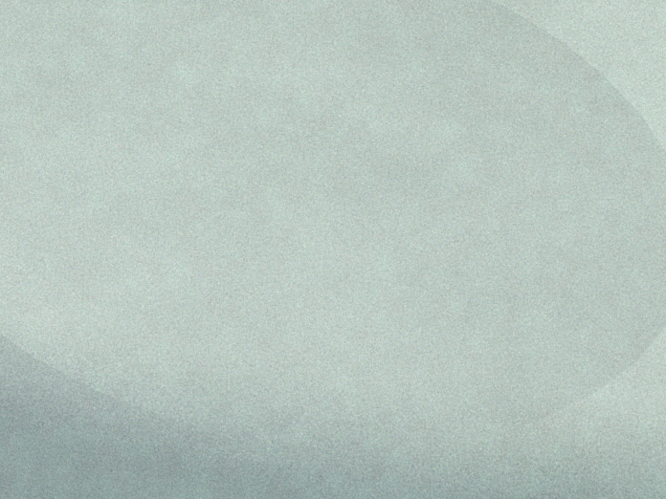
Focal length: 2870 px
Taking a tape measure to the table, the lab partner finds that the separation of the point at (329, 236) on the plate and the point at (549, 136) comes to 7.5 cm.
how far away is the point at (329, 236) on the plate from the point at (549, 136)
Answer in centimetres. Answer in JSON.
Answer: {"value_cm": 7.5}
